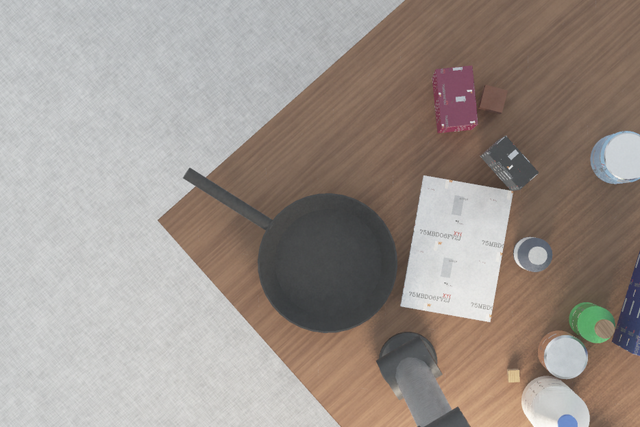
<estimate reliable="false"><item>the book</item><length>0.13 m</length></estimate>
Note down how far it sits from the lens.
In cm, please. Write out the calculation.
Actual size ≈ 22.9 cm
Edges: (445, 313), (468, 183)
Size in the image = √((468 - 445)² + (313 - 183)²) = 132 px
Focal length ≈ 1580 px
Distance from the camera = focal length × actual size / size in the image = 1580 × 22.9 / 132 = 274.1 cm
